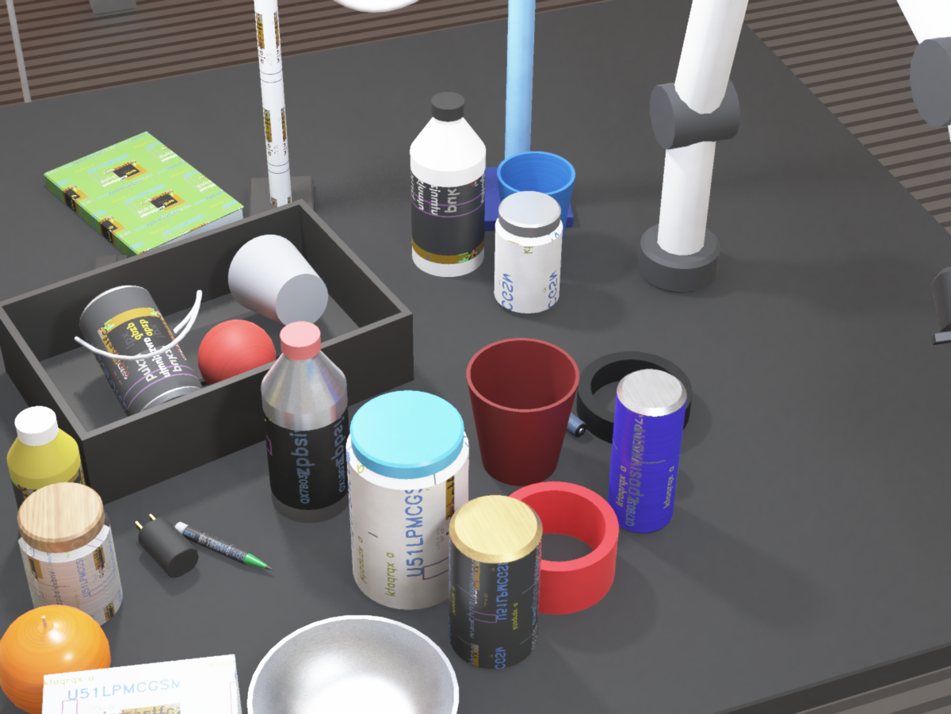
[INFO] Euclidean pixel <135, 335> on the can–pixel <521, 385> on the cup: 32 centimetres
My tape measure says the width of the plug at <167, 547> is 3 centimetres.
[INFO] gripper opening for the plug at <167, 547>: 3 centimetres
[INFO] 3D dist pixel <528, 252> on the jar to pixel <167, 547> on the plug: 45 centimetres
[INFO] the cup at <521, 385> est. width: 9 centimetres
